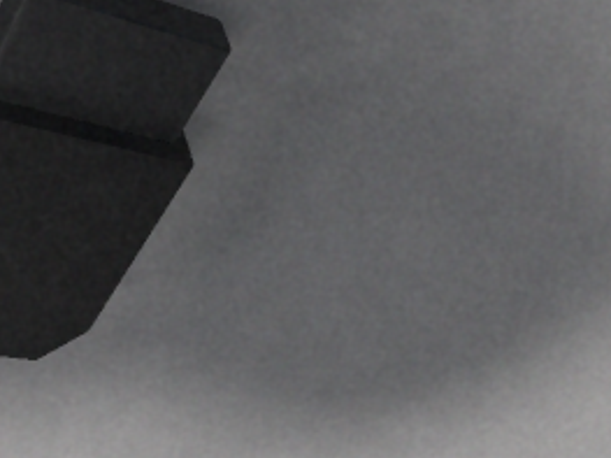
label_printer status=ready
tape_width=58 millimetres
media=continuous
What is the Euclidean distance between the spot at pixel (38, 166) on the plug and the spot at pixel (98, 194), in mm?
6
